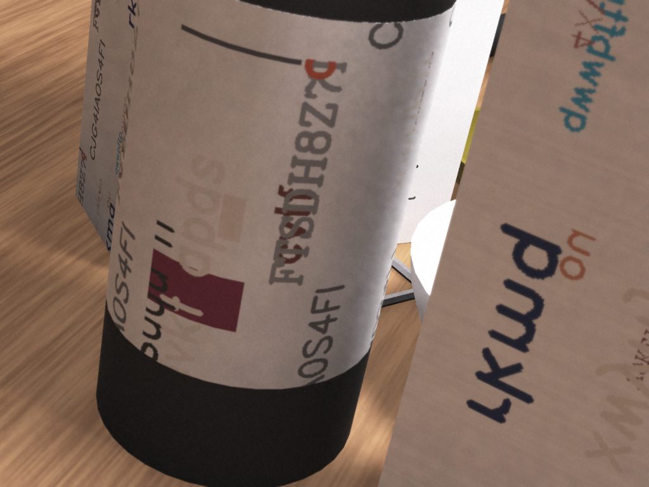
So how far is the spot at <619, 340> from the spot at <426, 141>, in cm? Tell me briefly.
23.1 cm or so.
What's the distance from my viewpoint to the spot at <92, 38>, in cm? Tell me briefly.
46 cm, roughly.
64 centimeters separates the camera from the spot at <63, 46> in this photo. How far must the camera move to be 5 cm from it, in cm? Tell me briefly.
Going by the figure you gave, it's 59 cm.
